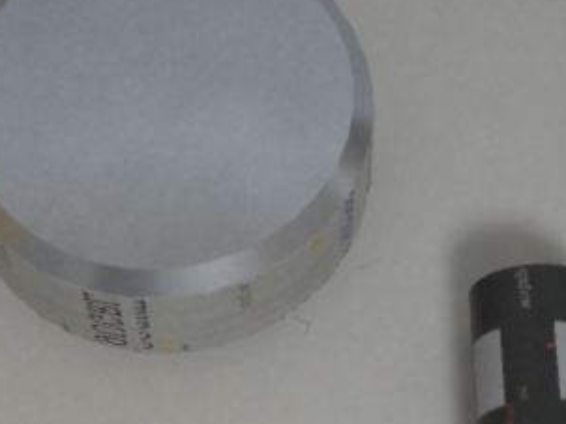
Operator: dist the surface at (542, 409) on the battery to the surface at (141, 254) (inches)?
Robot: Straight line: 3.2 in.
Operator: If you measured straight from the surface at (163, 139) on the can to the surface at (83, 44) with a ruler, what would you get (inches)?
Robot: I get 1.1 in.
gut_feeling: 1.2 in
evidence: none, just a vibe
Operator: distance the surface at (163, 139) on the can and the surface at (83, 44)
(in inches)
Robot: Approximately 1.1 in.
